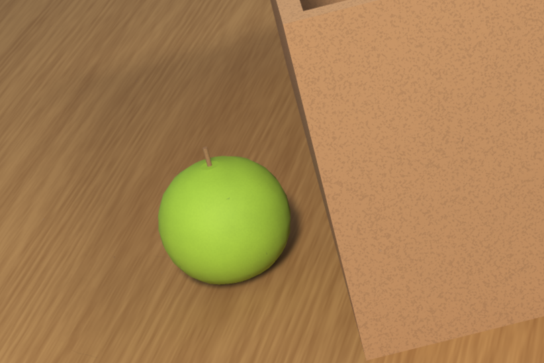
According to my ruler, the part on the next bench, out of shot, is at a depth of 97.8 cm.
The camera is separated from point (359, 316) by 87.7 cm.
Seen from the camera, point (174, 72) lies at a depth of 129 cm.
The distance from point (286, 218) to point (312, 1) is 28.6 cm.
